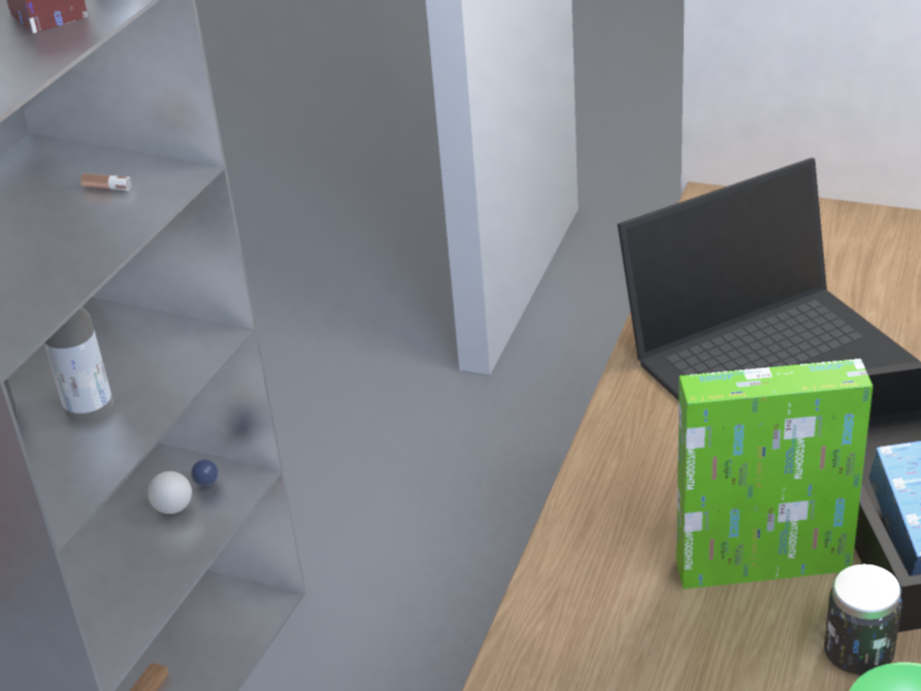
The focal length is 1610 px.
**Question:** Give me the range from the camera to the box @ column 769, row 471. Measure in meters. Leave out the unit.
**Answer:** 1.82

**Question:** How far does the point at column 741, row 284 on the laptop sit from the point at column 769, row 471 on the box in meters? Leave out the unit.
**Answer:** 0.55

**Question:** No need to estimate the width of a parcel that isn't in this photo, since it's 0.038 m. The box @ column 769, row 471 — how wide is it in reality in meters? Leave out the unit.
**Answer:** 0.21

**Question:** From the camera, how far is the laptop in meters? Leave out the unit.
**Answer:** 2.3

